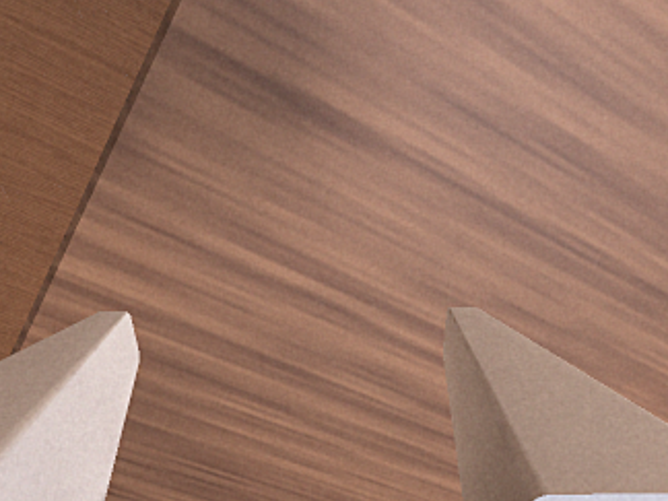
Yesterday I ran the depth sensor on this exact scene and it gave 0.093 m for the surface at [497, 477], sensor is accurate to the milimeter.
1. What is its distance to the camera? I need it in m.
That's given as 0.093 m.
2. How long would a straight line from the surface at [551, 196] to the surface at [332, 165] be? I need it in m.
Straight line: 0.073 m.
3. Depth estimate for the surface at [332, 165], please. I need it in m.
Depth: 0.194 m.
